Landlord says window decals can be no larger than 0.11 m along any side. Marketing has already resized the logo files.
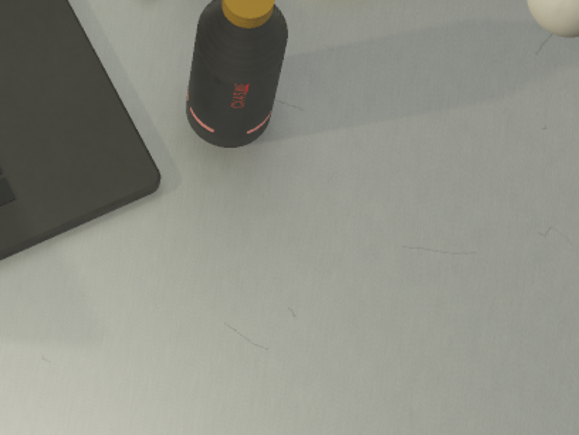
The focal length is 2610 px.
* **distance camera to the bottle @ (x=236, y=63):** 1.53 m.
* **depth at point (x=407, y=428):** 1.58 m.
